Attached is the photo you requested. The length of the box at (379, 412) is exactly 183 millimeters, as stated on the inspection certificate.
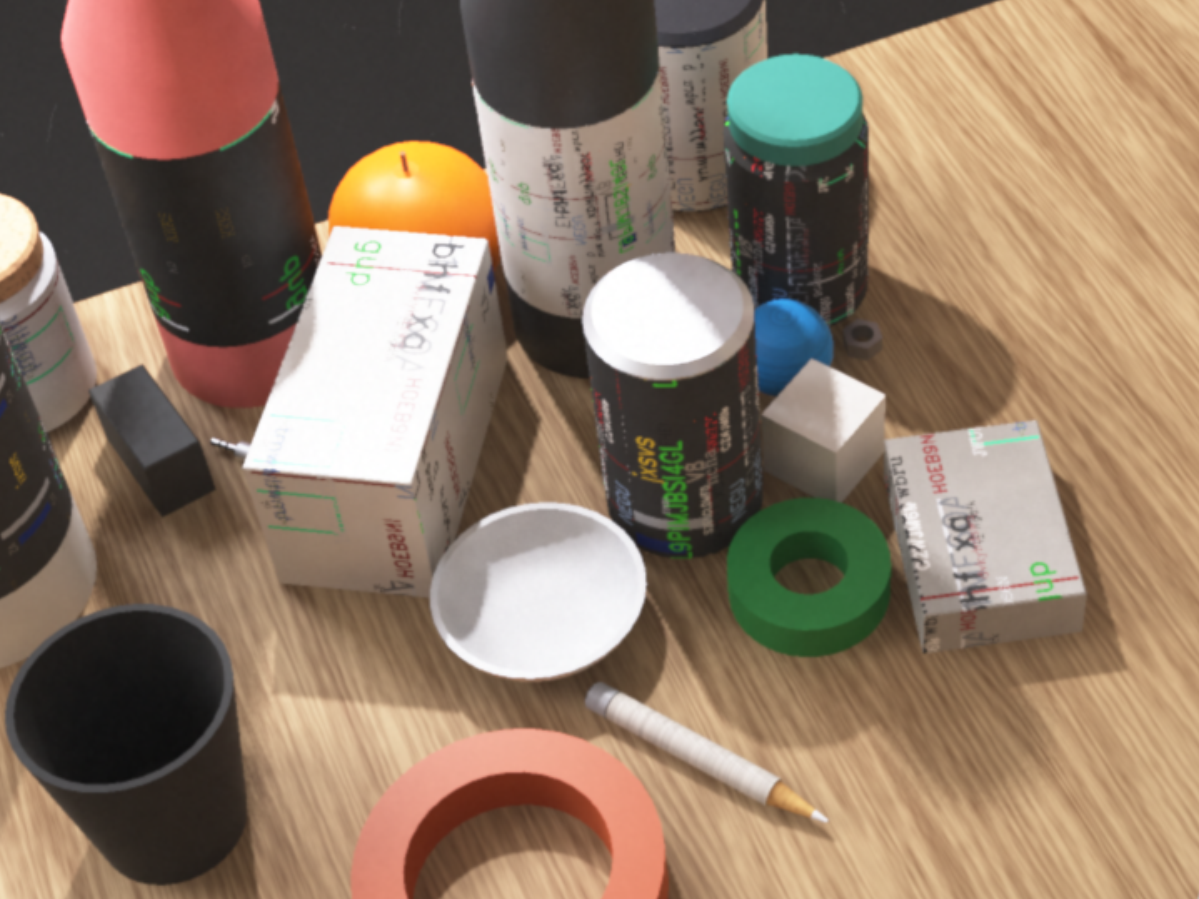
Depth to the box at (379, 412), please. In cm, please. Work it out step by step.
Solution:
True size ≈ 18.3 cm, as given
Edge pixels: (325, 587), (427, 236)
Size in pixels = √((427 - 325)² + (587 - 236)²) = 366 px
Focal length ≈ 2310 px
Distance = focal length · true size / size in pixels = 2310 · 18.3 / 366 = 115.5 cm
